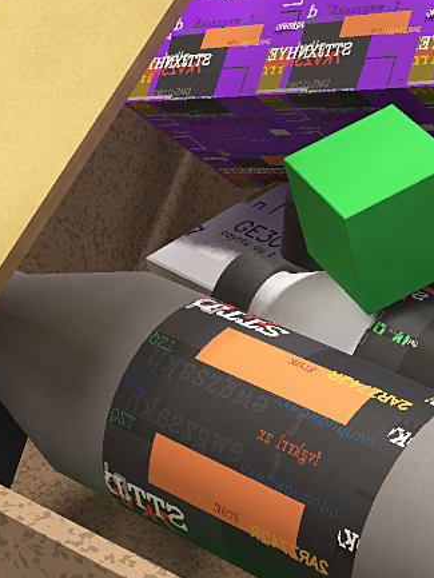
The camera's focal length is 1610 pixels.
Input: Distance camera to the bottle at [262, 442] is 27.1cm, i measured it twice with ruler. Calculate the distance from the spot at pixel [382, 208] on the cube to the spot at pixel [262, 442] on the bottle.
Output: 6.6cm
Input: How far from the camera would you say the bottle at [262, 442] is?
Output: 27.1cm
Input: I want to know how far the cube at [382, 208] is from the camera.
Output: 31.6cm
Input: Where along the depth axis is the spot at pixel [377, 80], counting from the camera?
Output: 36cm
